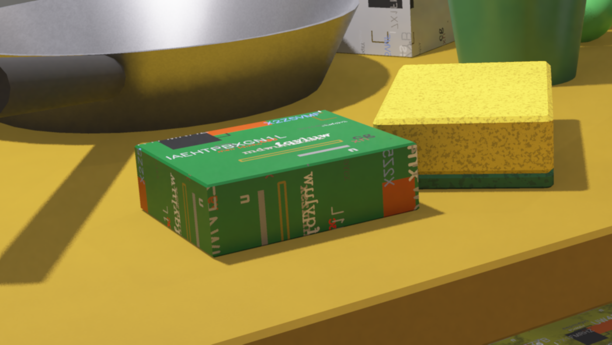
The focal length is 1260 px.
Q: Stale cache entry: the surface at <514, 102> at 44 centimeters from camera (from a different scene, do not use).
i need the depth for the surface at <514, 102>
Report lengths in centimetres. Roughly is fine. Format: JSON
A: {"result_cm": 52}
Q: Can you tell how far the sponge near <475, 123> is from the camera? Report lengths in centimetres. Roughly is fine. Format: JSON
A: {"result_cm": 50}
